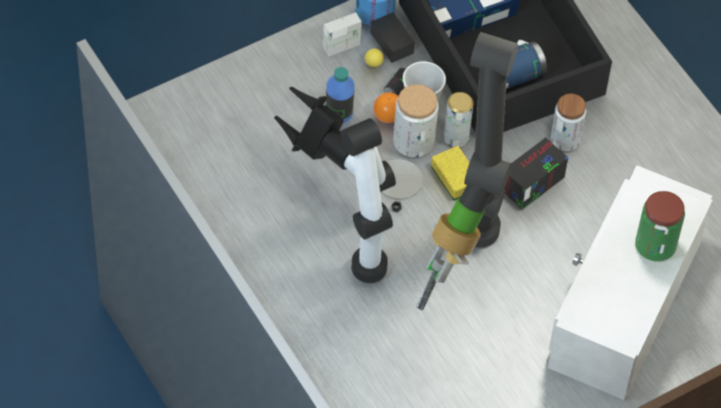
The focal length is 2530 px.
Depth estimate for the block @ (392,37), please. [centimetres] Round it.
roughly 541 cm
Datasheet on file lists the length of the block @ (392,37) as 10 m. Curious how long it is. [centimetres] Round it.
It looks closer to 10 cm, so I'd double-check that 10 m.
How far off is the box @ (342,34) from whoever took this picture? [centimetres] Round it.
roughly 538 cm
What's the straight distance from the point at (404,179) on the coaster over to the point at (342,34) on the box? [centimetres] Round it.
roughly 36 cm
